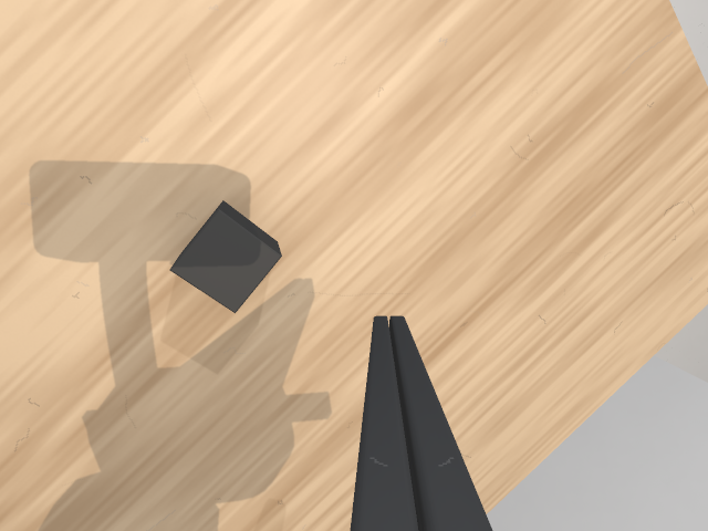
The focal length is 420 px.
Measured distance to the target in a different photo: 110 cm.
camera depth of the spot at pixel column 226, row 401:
19.1 cm.
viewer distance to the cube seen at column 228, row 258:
14.8 cm.
